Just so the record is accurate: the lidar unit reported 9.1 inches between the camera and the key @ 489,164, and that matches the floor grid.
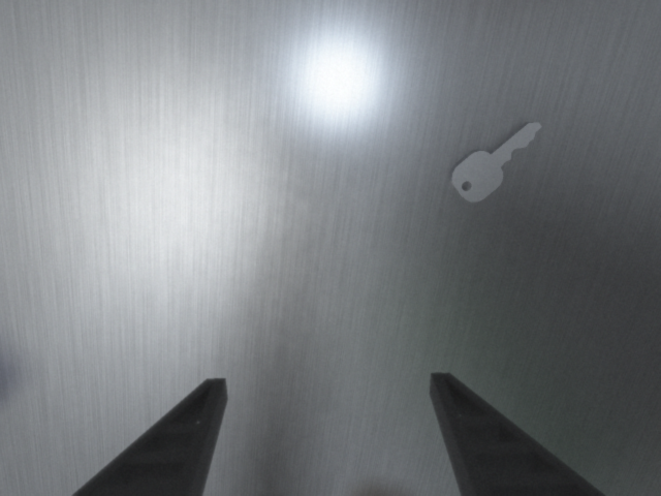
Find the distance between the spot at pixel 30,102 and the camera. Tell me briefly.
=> The camera is separated from the spot at pixel 30,102 by 8.4 inches.
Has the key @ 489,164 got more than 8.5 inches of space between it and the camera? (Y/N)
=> Y
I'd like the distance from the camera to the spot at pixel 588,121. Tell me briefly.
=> The spot at pixel 588,121 sits 9.1 inches from the camera.
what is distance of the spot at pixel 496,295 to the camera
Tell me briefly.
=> The camera sees the spot at pixel 496,295 at a depth of 10.4 inches.
